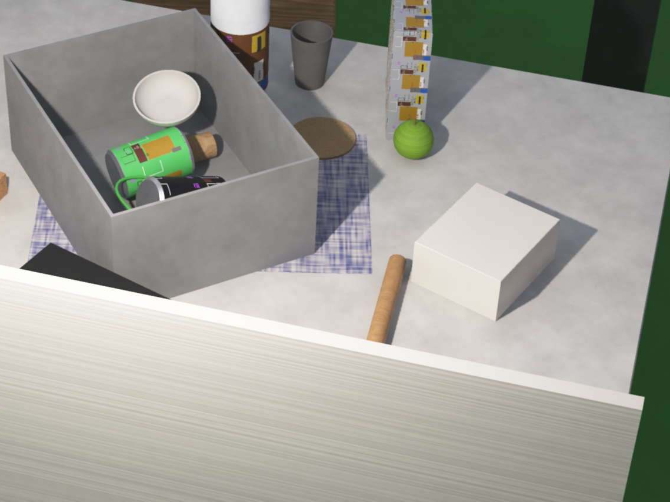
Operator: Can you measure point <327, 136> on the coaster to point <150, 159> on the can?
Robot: about 31 centimetres
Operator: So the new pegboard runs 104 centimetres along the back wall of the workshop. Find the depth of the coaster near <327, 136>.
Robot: about 276 centimetres
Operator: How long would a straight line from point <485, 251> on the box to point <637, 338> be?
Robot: about 24 centimetres
